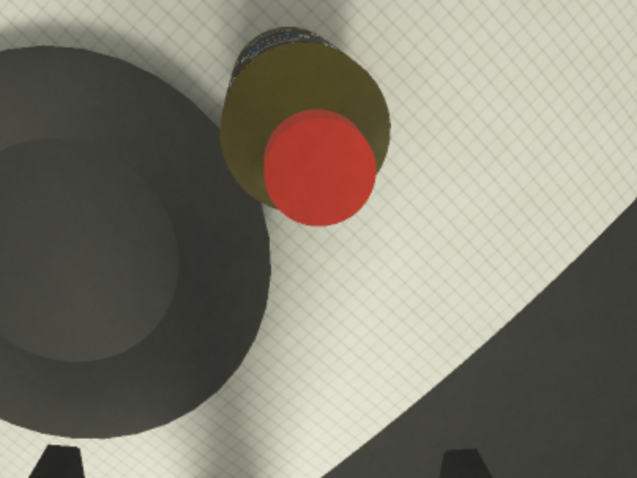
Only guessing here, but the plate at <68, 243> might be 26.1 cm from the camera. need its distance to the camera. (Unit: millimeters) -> 359 millimetres
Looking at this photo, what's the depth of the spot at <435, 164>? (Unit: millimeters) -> 366 millimetres
